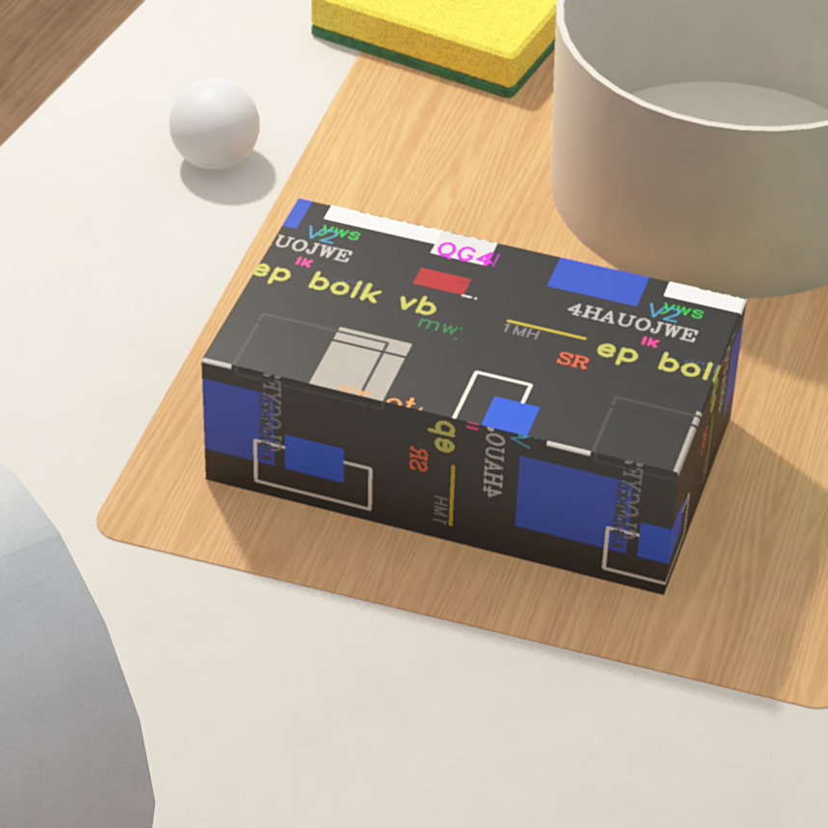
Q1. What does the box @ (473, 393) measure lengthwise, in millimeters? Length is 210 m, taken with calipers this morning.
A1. About 210 mm, going by the photo. Is 210 m a typo?

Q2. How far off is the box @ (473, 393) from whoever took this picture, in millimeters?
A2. 1098 mm

